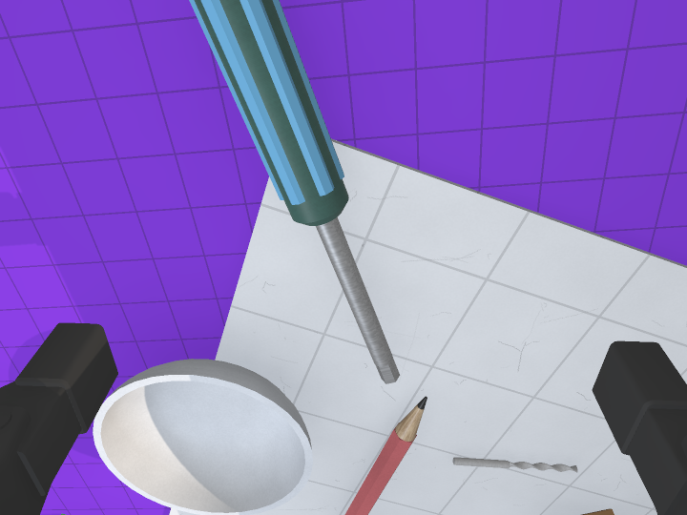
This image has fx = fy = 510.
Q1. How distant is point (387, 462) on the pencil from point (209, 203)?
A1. Around 13.4 cm.

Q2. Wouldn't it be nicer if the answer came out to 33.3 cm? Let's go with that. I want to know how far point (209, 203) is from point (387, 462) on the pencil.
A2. Around 13.4 cm.

